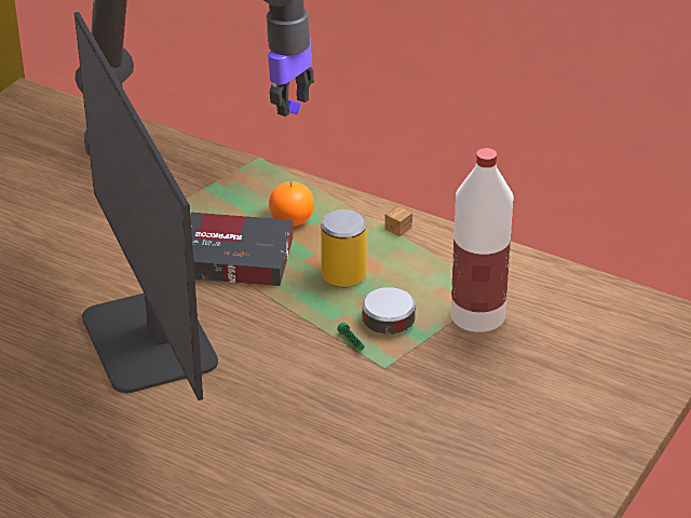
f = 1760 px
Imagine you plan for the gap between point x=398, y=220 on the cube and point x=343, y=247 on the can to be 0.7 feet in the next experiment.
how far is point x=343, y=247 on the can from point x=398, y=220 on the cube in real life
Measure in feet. 0.6
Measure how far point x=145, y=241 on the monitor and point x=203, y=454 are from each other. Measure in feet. 1.1
